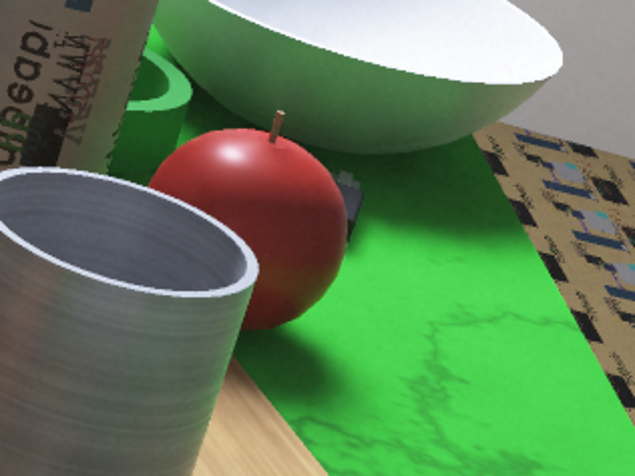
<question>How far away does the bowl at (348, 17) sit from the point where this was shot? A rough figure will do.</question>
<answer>around 120 centimetres</answer>
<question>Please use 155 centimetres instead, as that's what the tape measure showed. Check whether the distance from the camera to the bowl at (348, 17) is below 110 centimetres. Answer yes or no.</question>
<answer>no</answer>
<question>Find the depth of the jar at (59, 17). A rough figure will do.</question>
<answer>around 118 centimetres</answer>
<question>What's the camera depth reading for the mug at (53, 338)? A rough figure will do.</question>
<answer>around 91 centimetres</answer>
